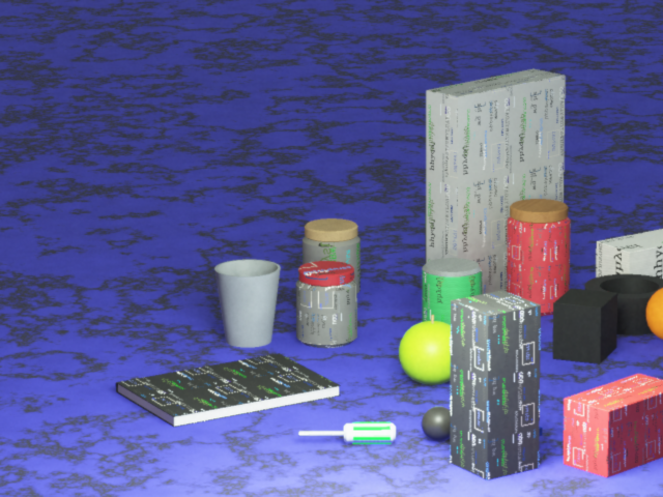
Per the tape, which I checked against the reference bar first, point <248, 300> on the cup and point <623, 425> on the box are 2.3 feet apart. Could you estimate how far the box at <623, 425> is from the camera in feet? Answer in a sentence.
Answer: The distance between the lens and the box at <623, 425> is 11.3 feet.
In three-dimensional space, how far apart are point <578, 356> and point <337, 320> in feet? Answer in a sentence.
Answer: The 3D distance between point <578, 356> and point <337, 320> comes to 1.1 feet.
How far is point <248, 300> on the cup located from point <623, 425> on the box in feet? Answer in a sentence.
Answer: Measured point to point, point <248, 300> on the cup and point <623, 425> on the box are 2.3 feet apart.
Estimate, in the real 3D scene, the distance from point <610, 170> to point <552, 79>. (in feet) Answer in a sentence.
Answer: The distance from point <610, 170> to point <552, 79> is 2.7 feet.
